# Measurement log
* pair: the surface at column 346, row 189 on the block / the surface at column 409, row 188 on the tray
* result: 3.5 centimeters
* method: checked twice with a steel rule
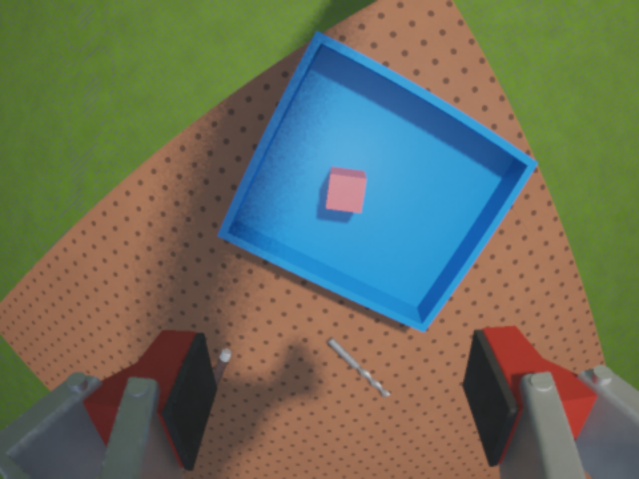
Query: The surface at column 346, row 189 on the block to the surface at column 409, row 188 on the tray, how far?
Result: 3.5 centimeters
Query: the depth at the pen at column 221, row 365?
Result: Around 24.3 centimeters
